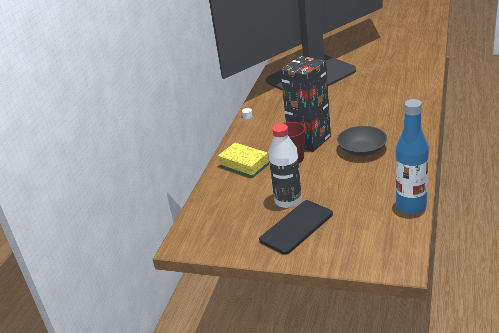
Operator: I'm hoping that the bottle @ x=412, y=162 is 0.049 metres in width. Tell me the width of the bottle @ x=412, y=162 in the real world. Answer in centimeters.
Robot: It measures about 5.8 centimetres.
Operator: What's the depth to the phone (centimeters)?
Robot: Close to 124.9 centimetres.
